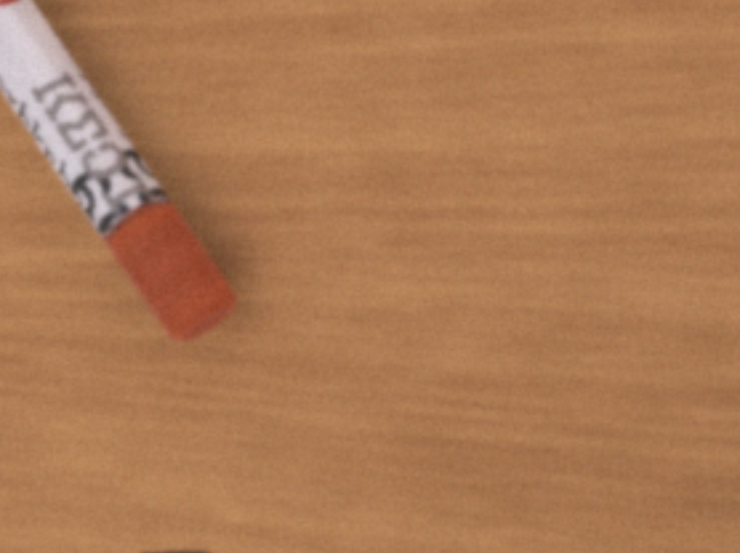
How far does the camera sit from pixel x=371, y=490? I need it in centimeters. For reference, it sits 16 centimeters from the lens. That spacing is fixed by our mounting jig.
16 centimeters
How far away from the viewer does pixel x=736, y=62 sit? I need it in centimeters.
about 13.3 centimeters
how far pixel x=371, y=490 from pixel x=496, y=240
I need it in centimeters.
about 3.4 centimeters
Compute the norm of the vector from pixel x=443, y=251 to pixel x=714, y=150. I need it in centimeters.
about 3.3 centimeters
